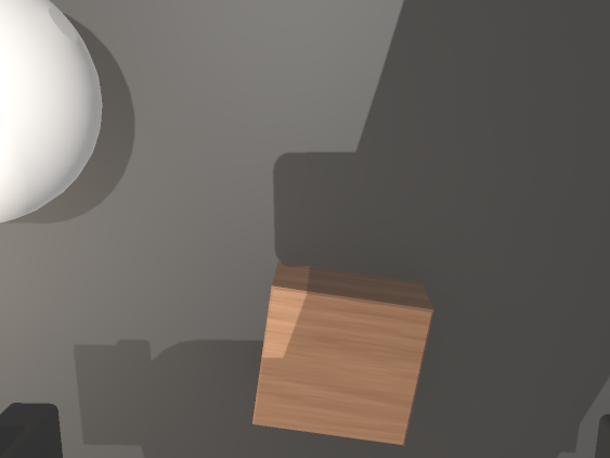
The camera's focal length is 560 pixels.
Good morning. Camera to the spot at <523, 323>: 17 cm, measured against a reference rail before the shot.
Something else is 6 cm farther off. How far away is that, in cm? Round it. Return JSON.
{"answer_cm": 23}
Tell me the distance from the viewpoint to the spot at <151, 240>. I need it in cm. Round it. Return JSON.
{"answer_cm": 17}
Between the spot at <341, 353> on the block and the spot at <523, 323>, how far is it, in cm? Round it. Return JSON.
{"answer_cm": 6}
